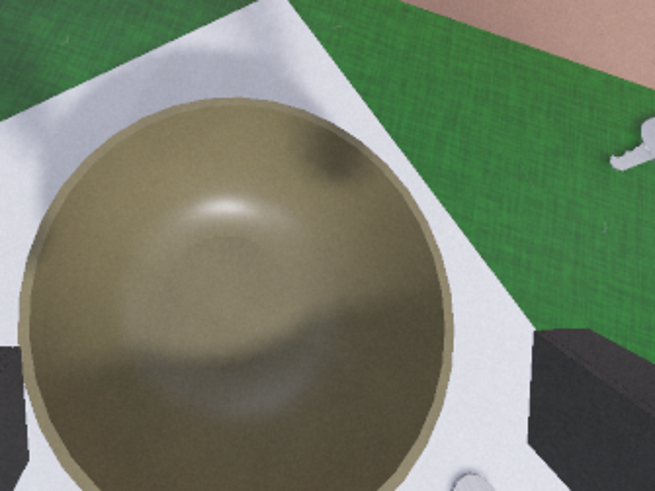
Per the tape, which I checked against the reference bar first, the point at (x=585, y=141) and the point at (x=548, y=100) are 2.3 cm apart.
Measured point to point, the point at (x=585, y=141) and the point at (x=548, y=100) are 2.3 cm apart.
